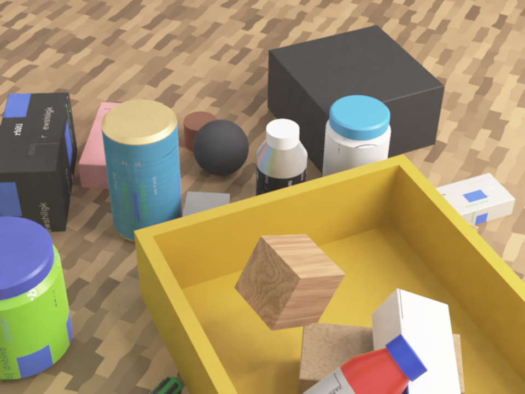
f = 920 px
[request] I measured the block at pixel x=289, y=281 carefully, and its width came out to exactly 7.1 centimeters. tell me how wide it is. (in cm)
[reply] 7.1 cm
